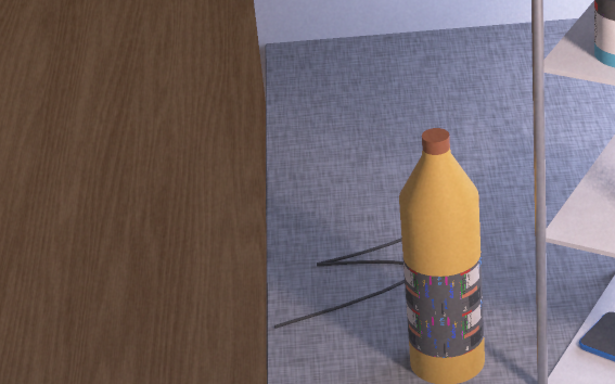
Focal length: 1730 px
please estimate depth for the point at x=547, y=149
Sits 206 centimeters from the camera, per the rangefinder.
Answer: 206 centimeters
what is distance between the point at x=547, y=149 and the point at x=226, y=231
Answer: 123 centimeters
